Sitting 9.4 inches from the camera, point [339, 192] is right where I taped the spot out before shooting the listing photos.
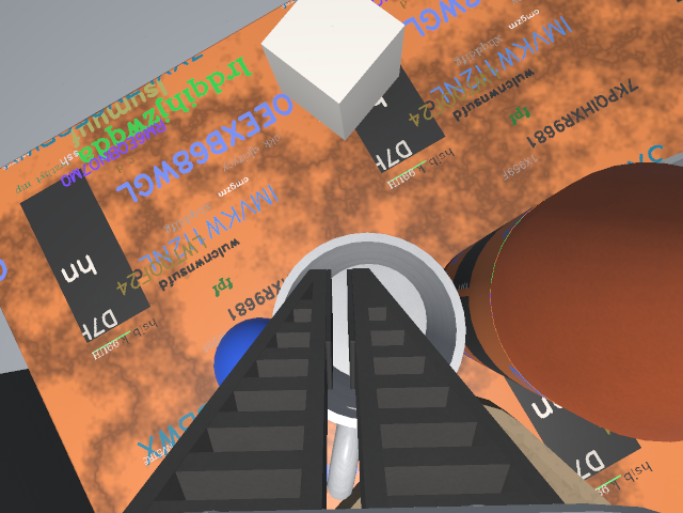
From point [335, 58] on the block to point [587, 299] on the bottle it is 6.1 inches.
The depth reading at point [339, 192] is 9.4 inches.
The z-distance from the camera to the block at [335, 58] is 7.9 inches.
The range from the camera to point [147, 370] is 9.3 inches.
